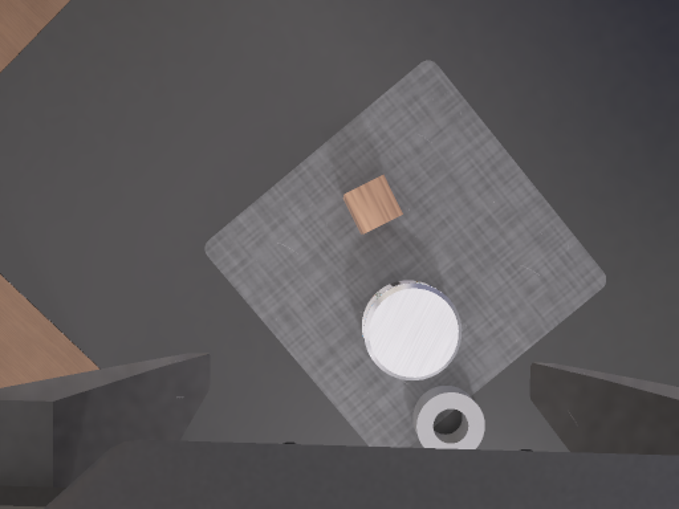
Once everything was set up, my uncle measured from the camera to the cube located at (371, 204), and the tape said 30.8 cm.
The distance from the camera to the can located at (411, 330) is 31.4 cm.
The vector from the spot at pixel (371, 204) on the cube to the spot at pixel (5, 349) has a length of 88.7 cm.
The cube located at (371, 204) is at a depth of 30.8 cm.
